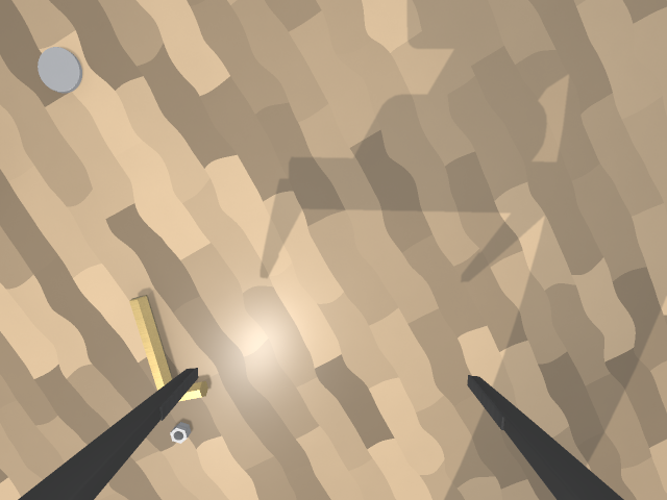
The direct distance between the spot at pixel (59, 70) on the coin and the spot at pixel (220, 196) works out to 10.4 cm.
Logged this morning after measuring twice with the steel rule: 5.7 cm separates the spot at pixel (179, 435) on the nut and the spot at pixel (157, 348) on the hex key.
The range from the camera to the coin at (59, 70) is 13.1 cm.
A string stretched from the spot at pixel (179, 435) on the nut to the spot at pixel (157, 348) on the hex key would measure 5.7 cm.
